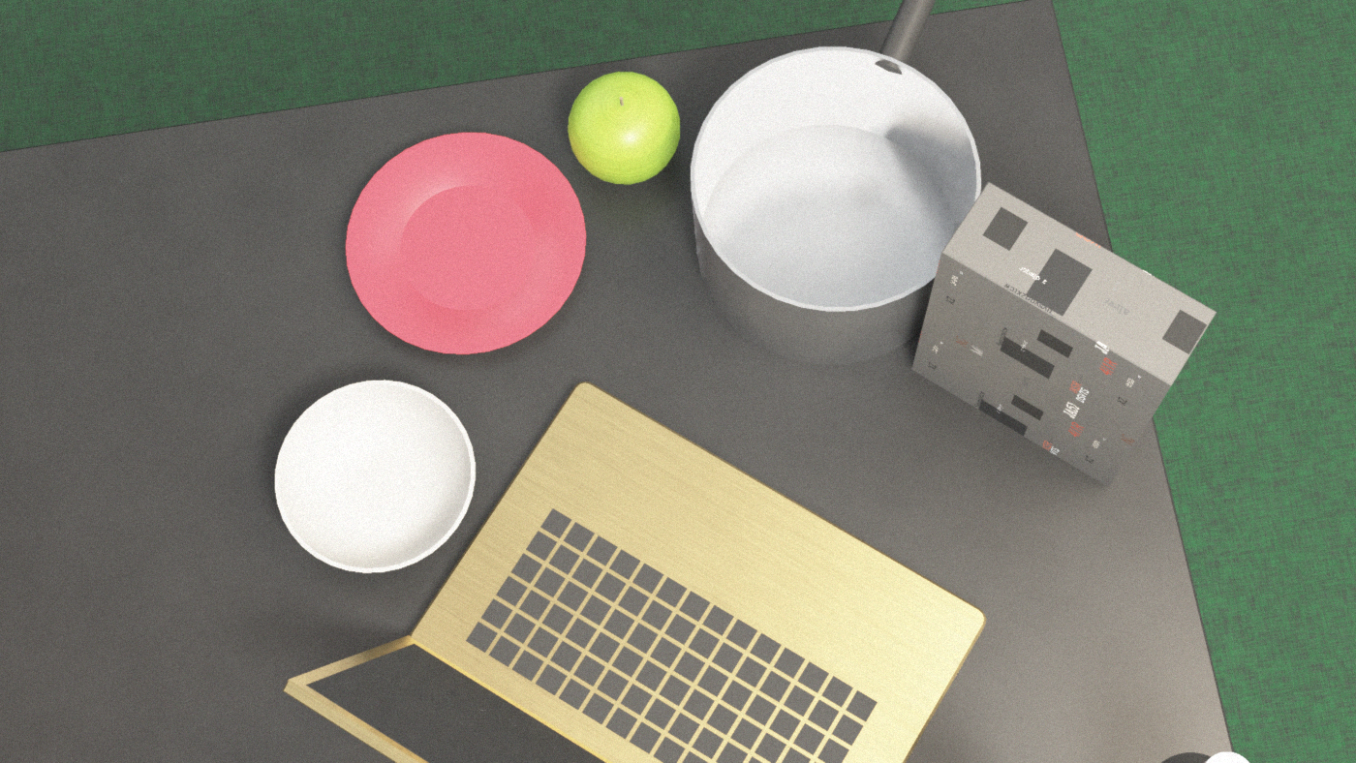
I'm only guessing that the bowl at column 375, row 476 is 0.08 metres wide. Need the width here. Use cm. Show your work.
Distance from the camera ≈ 146.8 cm
Edge pixels: (275, 476), (474, 476)
Apparent span = 474 - 275 = 199 px
Focal length ≈ 2110 px
True span = distance from the camera × apparent span / focal length = 146.8 × 199 / 2110 = 13.8 cm
